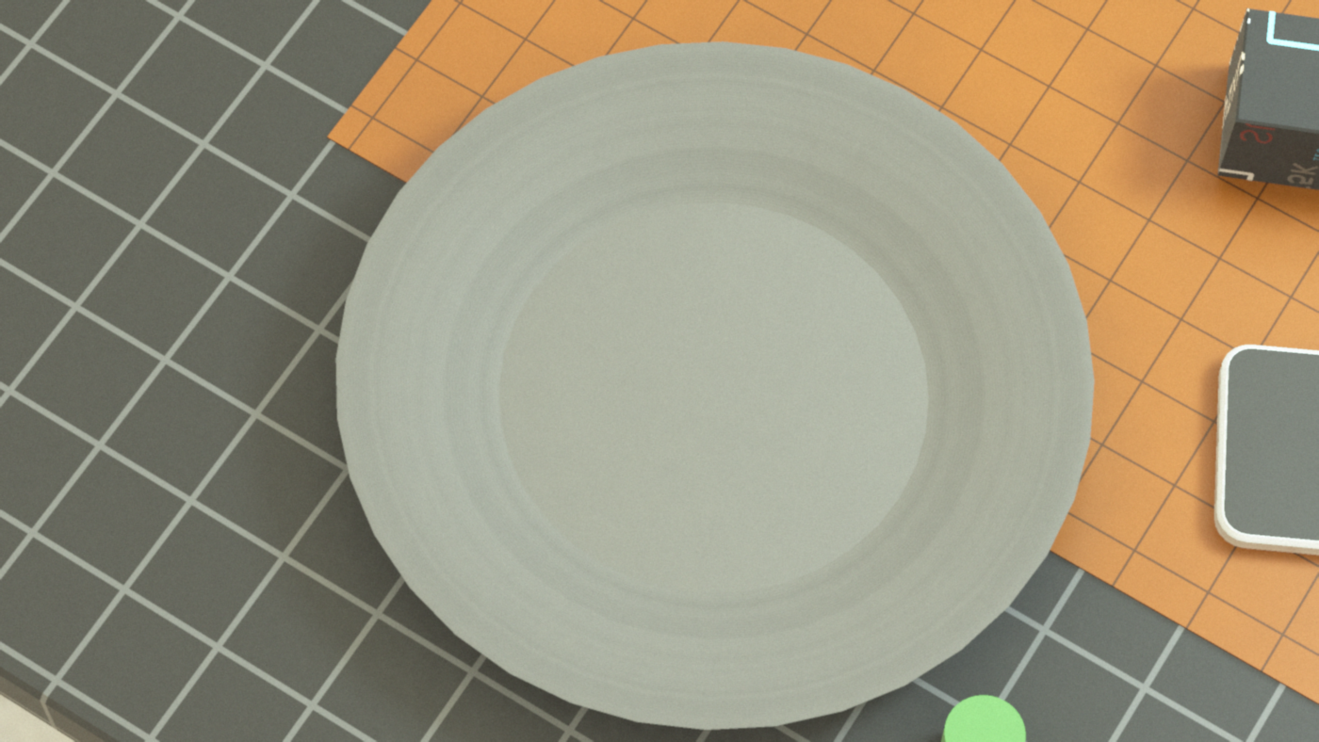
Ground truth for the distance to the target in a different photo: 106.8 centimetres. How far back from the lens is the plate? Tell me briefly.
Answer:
The distance between the lens and the plate is 110.4 centimetres.
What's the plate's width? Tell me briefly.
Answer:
The span of the plate from edge to edge is 23.9 centimetres.
